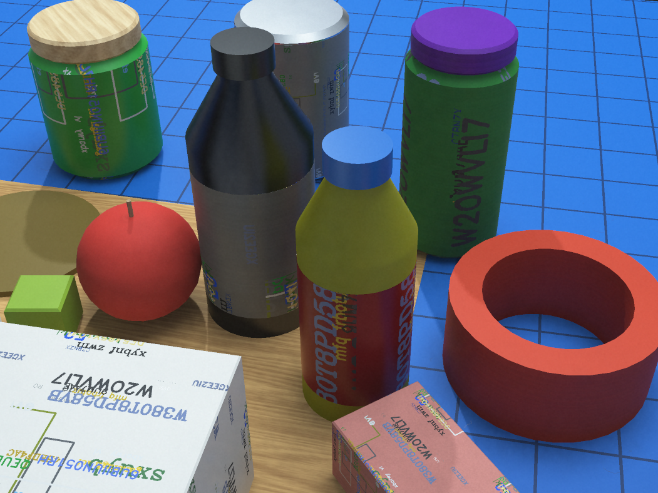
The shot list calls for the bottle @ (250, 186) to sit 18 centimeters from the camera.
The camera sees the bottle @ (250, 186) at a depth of 42.6 centimeters.
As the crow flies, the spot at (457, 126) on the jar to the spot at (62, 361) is 23.9 centimeters.
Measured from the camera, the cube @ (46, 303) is 47 centimeters away.
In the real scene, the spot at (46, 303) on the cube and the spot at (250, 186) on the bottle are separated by 13.4 centimeters, point to point.
